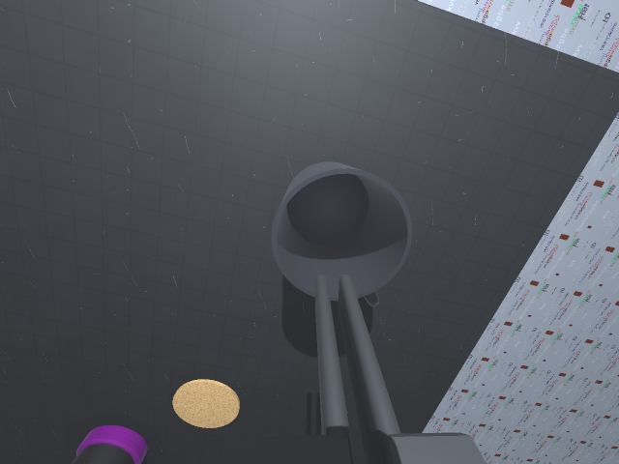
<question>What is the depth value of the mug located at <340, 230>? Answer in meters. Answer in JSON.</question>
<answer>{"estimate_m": 0.252}</answer>
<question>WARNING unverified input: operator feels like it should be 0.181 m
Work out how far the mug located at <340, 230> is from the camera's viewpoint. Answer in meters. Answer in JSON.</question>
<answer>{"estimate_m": 0.252}</answer>
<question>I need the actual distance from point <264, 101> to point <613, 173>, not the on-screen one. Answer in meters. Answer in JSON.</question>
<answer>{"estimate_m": 1.561}</answer>
